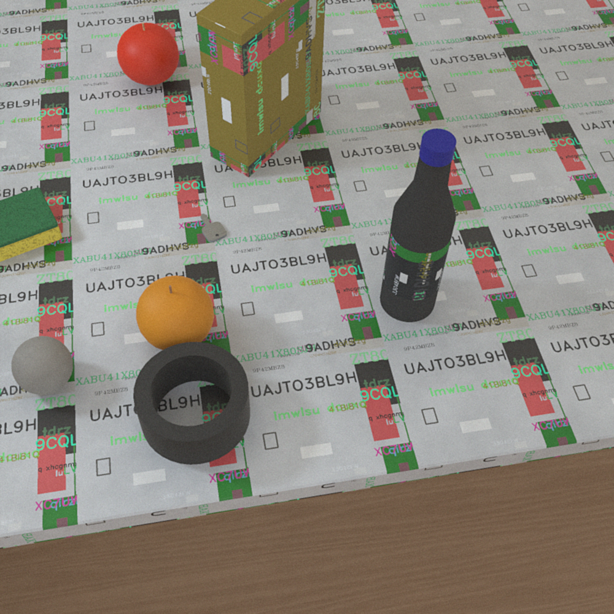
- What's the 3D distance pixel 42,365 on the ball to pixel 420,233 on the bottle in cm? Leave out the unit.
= 37.7
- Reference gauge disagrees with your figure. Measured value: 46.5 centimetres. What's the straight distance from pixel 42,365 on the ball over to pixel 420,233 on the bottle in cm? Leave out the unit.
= 46.5
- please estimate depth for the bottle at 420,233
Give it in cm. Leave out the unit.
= 94.4
